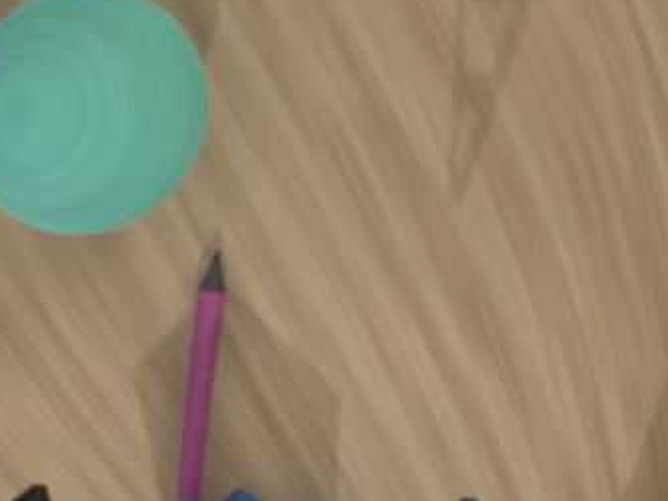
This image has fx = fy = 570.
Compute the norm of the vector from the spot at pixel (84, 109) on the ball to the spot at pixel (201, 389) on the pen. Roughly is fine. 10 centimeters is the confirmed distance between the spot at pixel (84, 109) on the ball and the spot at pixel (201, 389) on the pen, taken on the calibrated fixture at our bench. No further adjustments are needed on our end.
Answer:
10 centimeters
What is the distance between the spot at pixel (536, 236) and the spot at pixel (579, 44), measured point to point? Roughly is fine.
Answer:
About 6 centimeters
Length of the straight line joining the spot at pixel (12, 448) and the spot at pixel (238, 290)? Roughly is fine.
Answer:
About 11 centimeters
